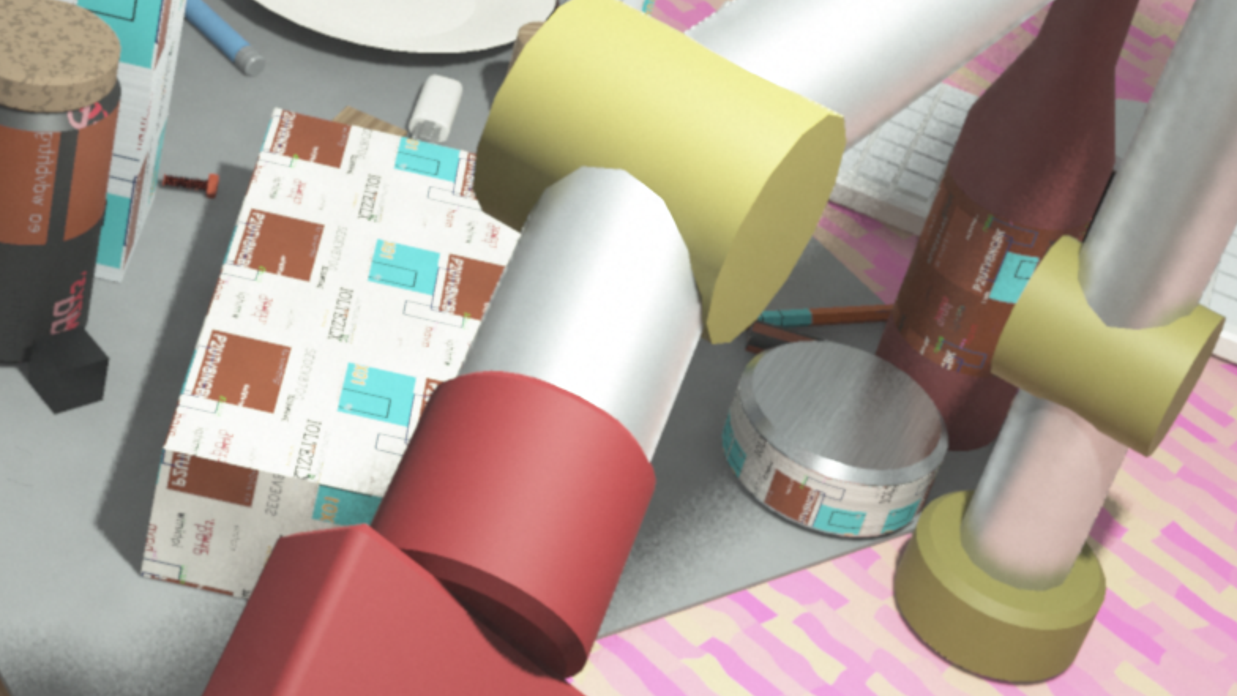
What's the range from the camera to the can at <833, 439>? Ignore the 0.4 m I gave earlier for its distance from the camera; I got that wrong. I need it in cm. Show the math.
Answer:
Real span ≈ 8.3 cm
Opposite edges: (733, 399), (934, 479)
Span in pixels = √((934 − 733)² + (479 − 399)²) = 216 px
Focal length ≈ 2340 px
Distance = focal length × real span ÷ span in pixels = 2340 × 8.3 ÷ 216 = 89.9 cm
